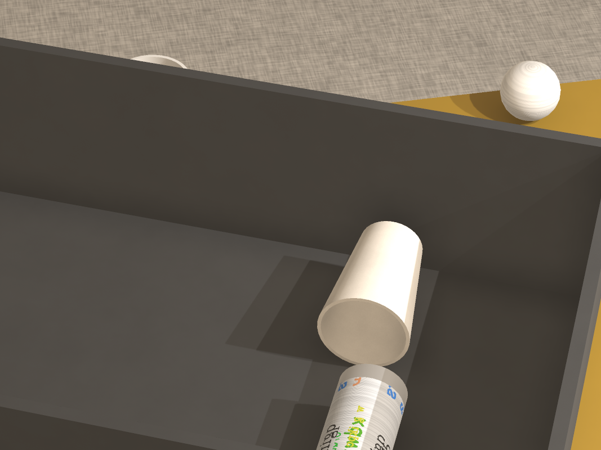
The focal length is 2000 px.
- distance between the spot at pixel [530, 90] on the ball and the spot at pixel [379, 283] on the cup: 1.1ft
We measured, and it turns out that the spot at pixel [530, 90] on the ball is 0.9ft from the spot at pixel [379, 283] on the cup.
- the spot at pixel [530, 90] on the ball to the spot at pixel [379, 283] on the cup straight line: 0.9ft
